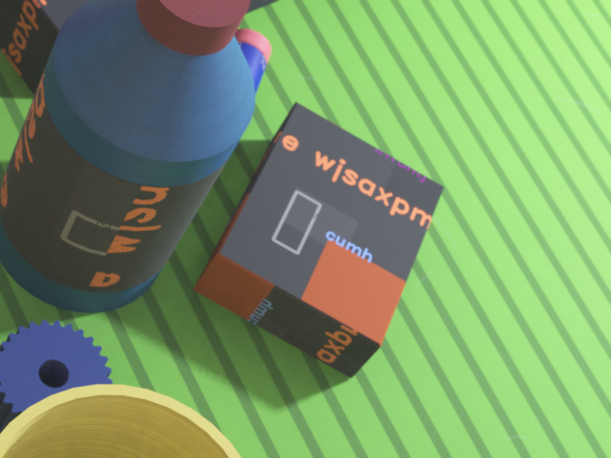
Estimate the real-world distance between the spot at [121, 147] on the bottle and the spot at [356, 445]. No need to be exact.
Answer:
15 cm
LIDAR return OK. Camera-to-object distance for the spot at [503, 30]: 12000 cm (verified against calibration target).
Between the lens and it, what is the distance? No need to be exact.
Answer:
Roughly 65 cm. The 12000 cm figure must have the wrong number or unit.
